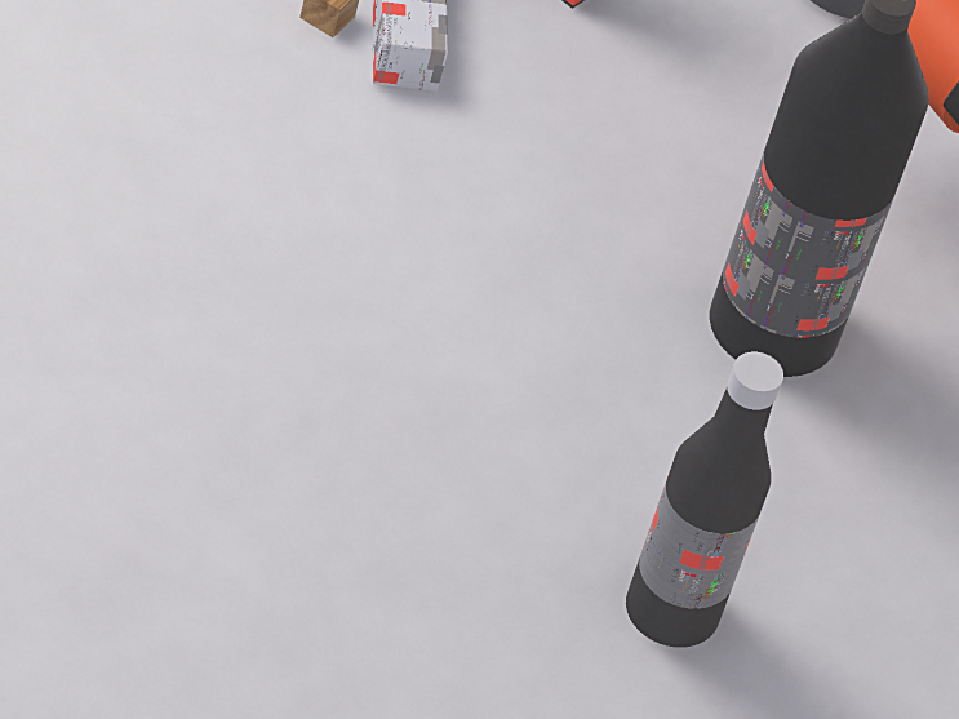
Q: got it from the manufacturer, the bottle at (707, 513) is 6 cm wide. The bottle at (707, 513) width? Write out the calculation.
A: True size ≈ 6.0 cm, as given
Answer: 6.0 cm
